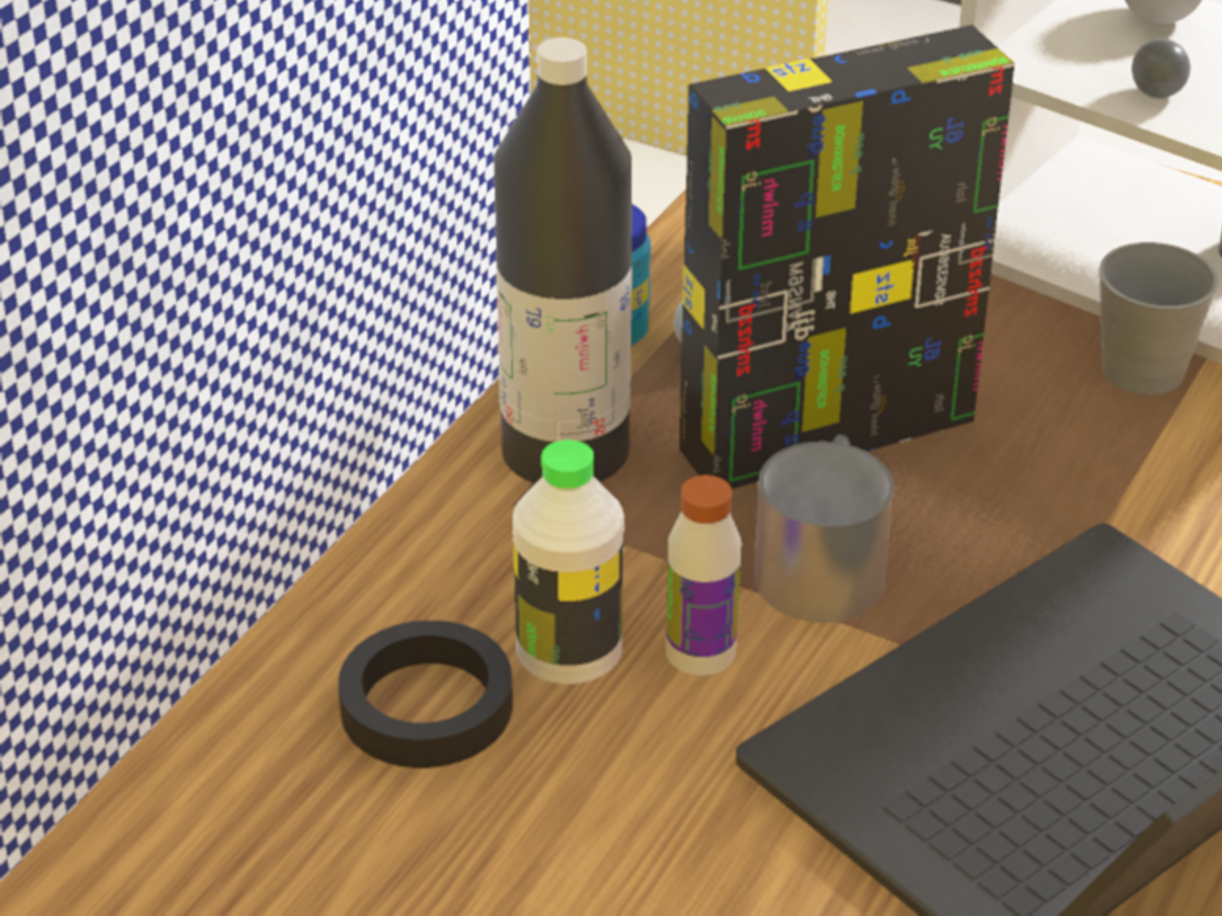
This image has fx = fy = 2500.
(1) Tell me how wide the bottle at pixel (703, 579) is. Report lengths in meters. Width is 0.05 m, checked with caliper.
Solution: 0.05 m
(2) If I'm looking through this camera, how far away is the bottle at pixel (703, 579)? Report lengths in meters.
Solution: 1.76 m
